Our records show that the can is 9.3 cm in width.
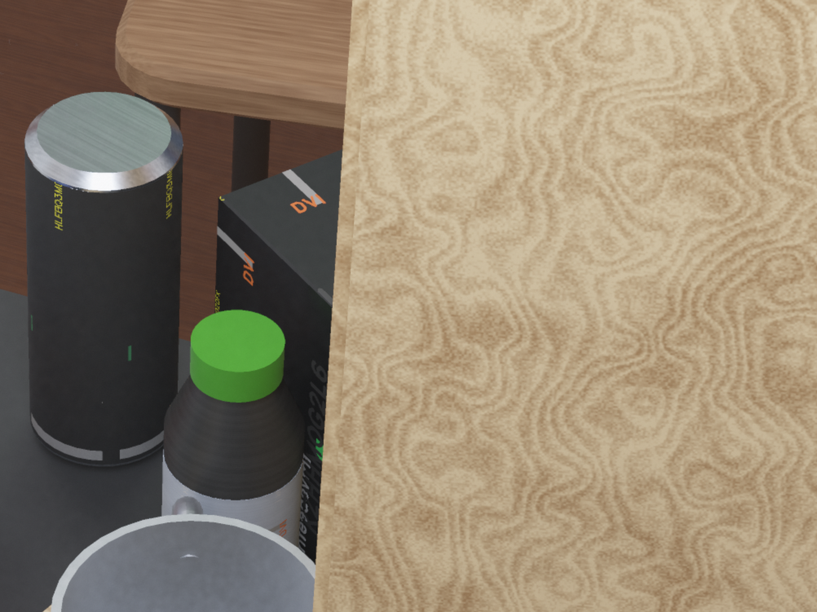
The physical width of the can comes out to 9.3 cm.
